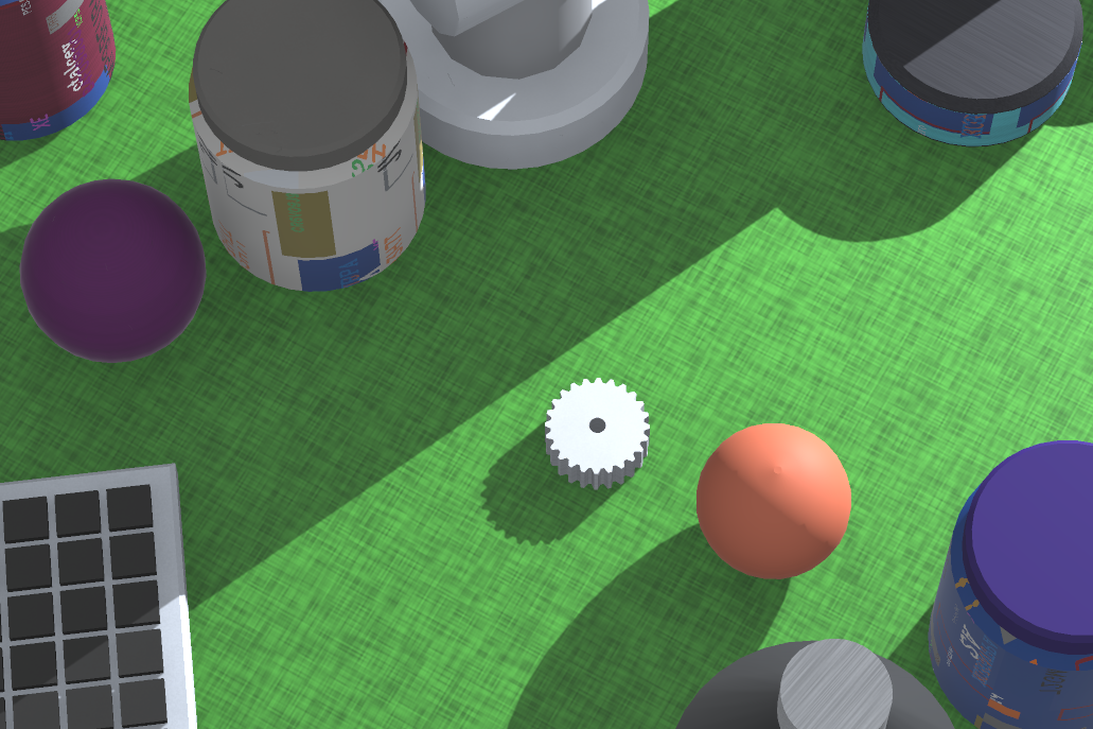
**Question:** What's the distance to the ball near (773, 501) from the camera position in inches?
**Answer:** 47.1 in

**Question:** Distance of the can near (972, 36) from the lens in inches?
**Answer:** 51.5 in

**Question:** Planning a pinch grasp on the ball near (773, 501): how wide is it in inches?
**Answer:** 2.2 in

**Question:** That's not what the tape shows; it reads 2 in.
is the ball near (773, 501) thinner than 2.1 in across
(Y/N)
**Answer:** Y

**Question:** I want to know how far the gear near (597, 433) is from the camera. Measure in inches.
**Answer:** 45 in

